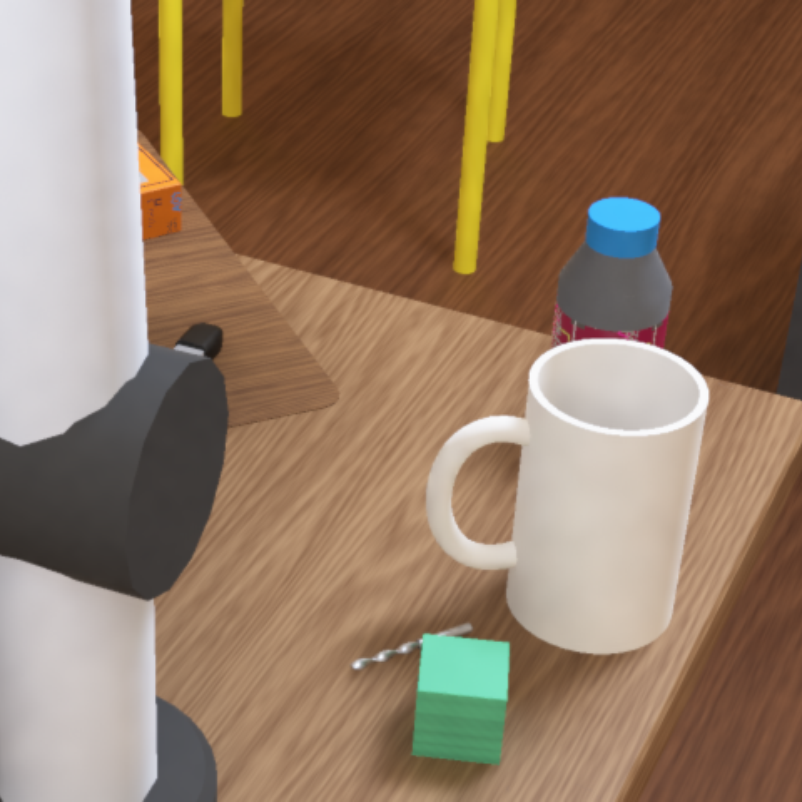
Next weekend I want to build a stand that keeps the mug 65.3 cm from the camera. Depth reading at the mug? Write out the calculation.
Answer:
True span: about 9.8 cm
Edge pixels: (431, 467), (688, 510)
Apparent span = sqrt((688 - 431)^2 + (510 - 467)^2) = 261 px
Focal length: about 2010 px
Distance = focal length * true span / apparent span = 2010 * 9.8 / 261 = 75.5 cm
